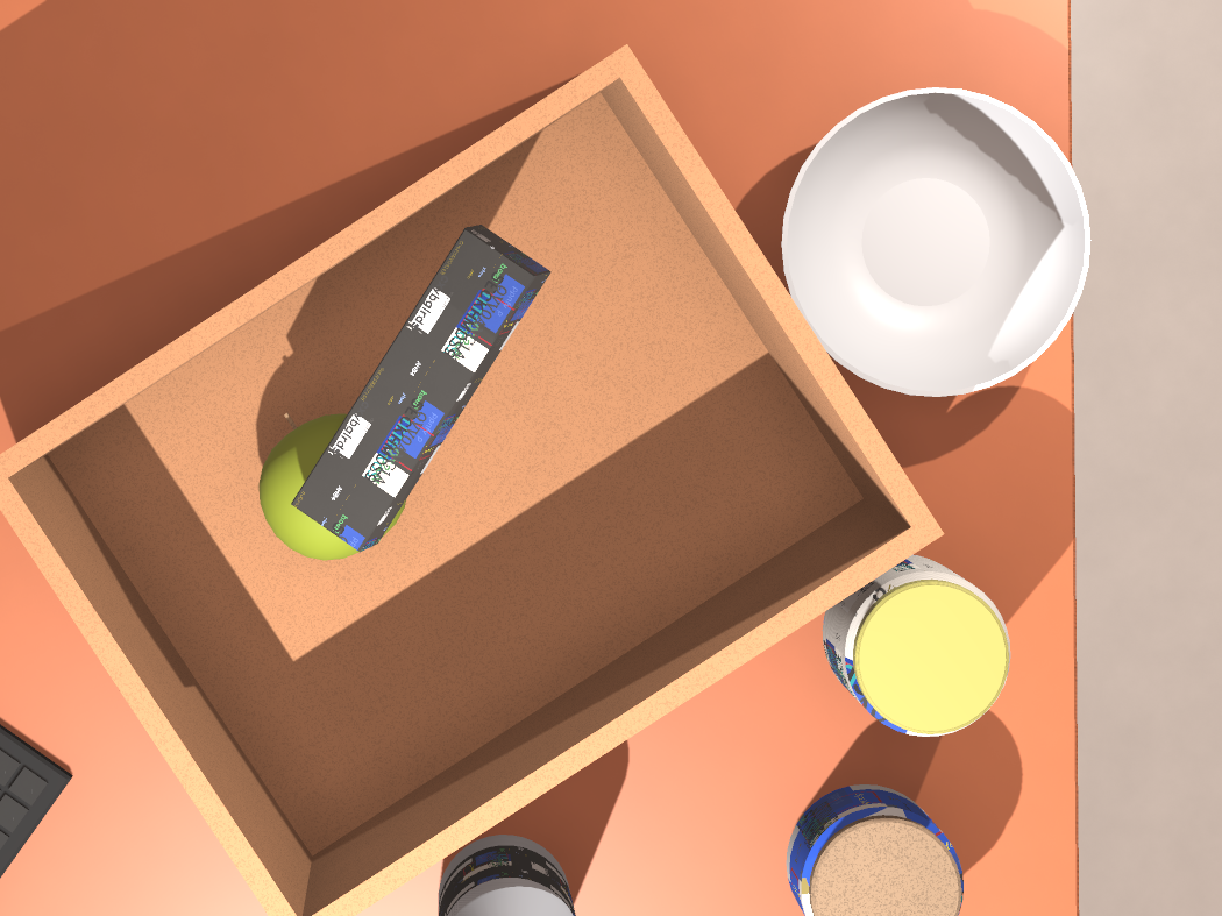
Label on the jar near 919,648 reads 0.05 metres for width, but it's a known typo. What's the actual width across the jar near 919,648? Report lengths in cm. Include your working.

Distance ≈ 211.3 cm
Opposite edges: (855, 696), (993, 604)
Apparent size = √((993 − 855)² + (696 − 604)²) = 166 px
Focal length ≈ 3950 px
True size = distance × apparent size / focal length = 211.3 × 166 / 3950 = 8.9 cm
